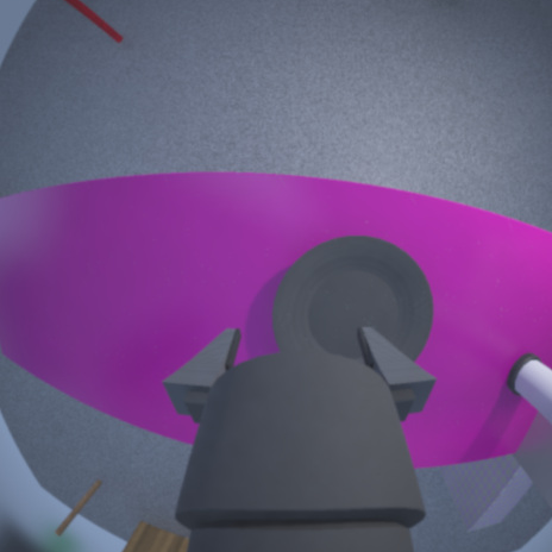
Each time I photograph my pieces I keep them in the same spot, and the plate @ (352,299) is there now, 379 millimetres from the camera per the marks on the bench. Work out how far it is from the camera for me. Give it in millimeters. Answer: In camera coordinates, the plate @ (352,299) has a depth of 379 millimetres.
